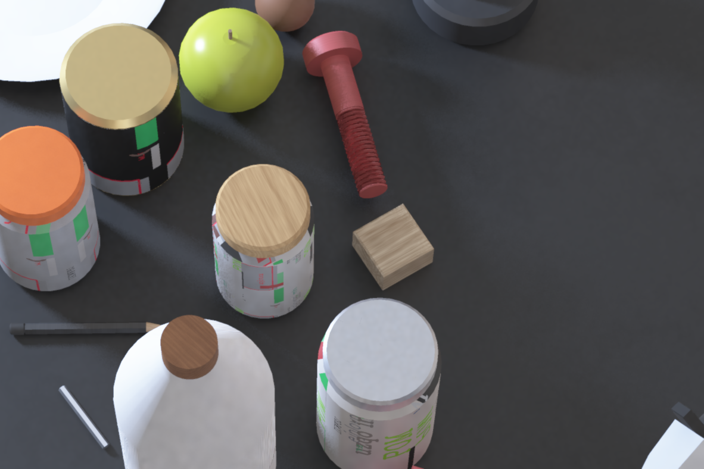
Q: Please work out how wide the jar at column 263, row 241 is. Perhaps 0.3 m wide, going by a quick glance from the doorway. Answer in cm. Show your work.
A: Depth ≈ 170.2 cm
Endpoints: (213, 241), (313, 241)
Size in pixels = 313 - 213 = 100 px
Focal length ≈ 2780 px
Real size = depth * size in pixels / focal length = 170.2 * 100 / 2780 = 6.1 cm
